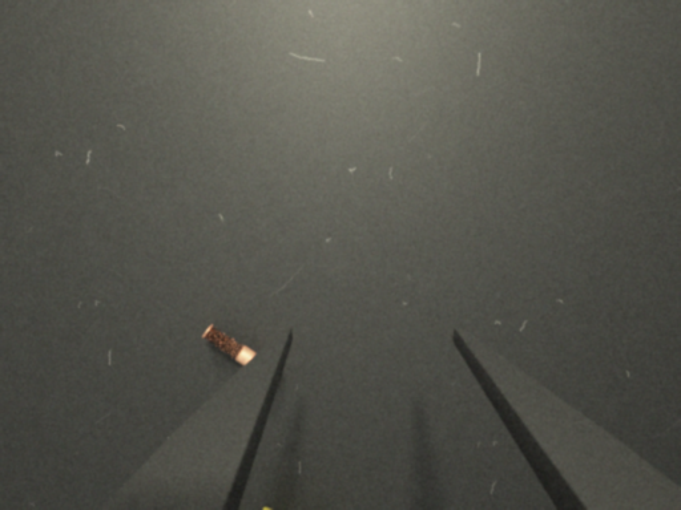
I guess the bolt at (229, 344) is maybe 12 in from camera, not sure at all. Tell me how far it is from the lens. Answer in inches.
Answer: 7.9 in.
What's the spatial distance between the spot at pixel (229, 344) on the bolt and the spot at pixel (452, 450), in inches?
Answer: 6.6 in.
